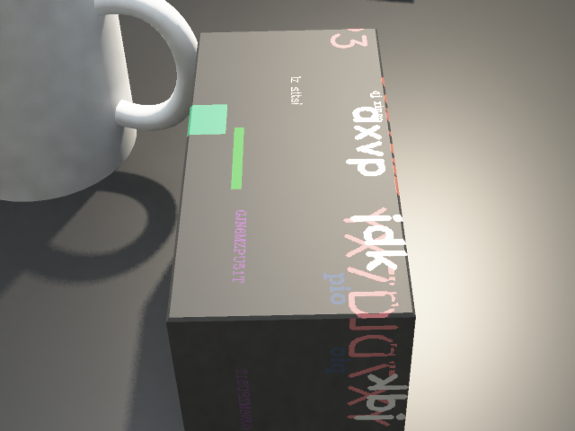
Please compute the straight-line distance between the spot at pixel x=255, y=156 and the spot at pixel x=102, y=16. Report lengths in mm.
106mm.

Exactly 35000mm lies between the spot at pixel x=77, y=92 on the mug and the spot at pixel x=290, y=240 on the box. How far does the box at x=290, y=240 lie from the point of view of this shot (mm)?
253mm.

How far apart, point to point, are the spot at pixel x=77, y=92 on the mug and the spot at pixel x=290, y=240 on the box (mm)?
Roughly 136mm. The 35000mm figure must have the wrong number or unit.

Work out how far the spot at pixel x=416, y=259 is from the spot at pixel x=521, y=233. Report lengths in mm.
42mm.

